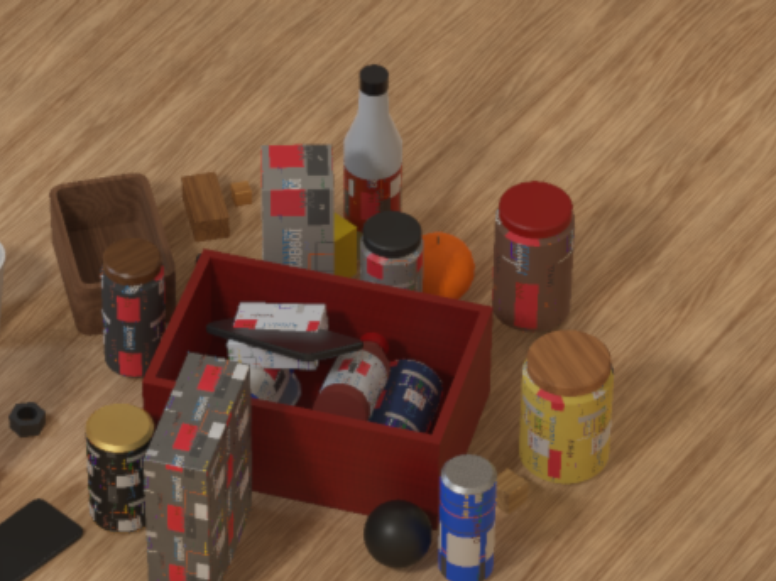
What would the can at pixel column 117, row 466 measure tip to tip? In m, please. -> 0.13 m.
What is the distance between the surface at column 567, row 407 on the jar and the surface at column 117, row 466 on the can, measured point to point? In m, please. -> 0.44 m.
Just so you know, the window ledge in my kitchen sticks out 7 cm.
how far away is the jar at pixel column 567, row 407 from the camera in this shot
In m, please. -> 4.41 m.
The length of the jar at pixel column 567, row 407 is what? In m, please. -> 0.15 m.
